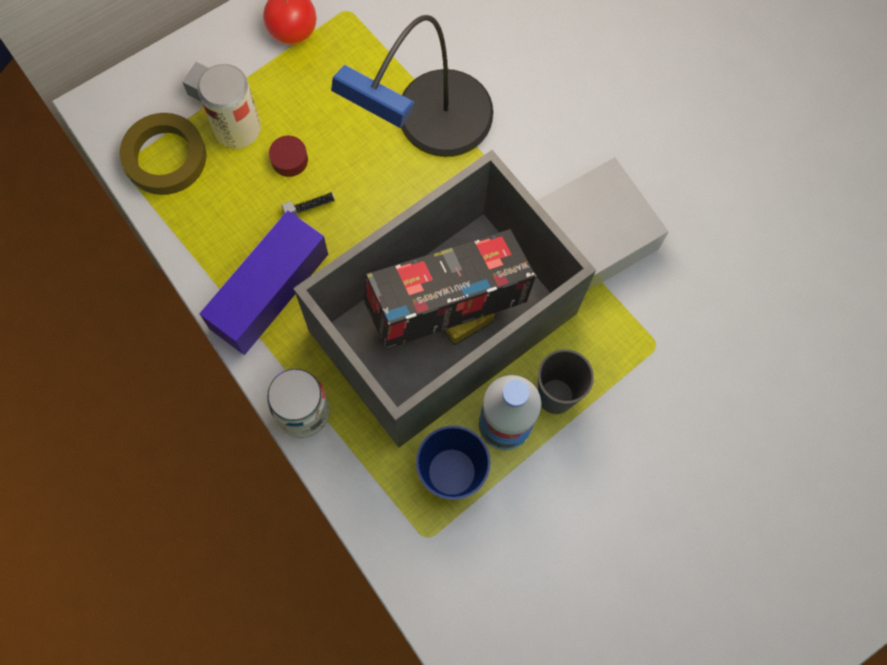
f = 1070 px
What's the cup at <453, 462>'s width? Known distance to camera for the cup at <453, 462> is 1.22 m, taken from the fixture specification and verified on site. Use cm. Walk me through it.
Distance ≈ 122.0 cm (as stated)
Endpoints: (420, 446), (486, 478)
Apparent span = sqrt((486 - 420)^2 + (478 - 446)^2) = 73 px
Actual span = distance * apparent span / focal length = 122.0 * 73 / 1070 = 8.3 cm
